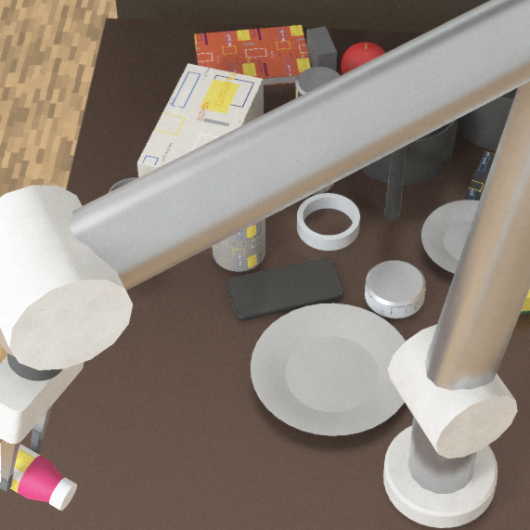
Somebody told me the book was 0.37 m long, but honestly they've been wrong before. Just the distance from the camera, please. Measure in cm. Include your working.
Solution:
Physical size ≈ 18.2 cm
Edge pixels: (197, 62), (307, 53)
Size in pixels = √((307 - 197)² + (62 - 53)²) = 110 px
Focal length ≈ 1500 px
Distance from the camera = focal length × physical size / size in pixels = 1500 × 18.2 / 110 = 248.2 cm
